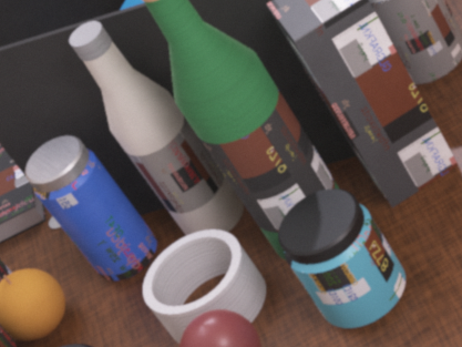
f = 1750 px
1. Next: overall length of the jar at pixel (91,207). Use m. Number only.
0.14
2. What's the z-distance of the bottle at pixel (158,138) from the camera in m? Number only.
1.49
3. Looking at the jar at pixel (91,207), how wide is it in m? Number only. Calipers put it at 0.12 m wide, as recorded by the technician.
0.12
